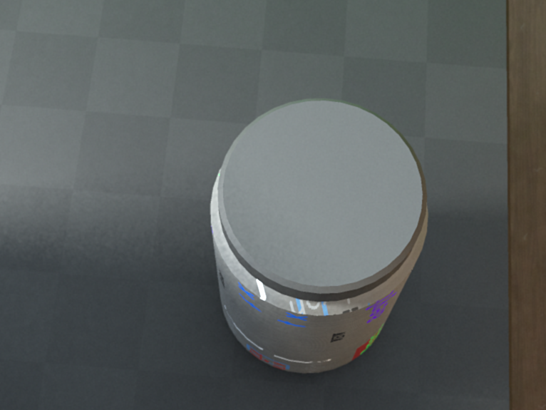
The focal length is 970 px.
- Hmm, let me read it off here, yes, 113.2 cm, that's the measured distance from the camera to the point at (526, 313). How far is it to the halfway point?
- 56.6 cm
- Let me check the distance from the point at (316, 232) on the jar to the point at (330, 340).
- 6.9 cm
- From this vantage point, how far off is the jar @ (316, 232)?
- 35.3 cm
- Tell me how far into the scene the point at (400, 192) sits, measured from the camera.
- 35.9 cm
